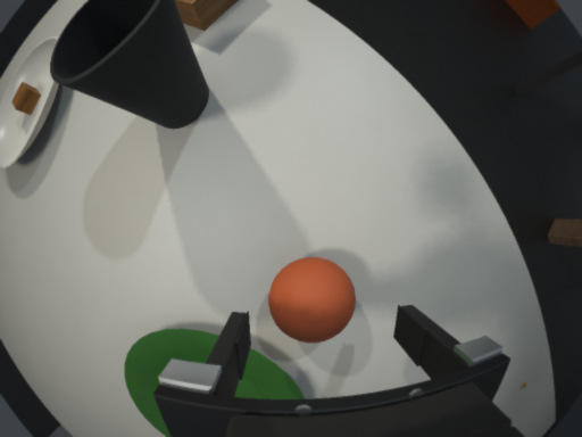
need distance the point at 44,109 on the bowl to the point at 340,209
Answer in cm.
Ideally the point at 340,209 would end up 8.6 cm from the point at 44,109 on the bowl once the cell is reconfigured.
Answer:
32.5 centimeters
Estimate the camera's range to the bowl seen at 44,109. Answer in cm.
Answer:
14.6 centimeters
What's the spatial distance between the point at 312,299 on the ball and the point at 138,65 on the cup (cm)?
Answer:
14.8 centimeters
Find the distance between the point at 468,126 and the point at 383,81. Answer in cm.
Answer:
93.4 centimeters
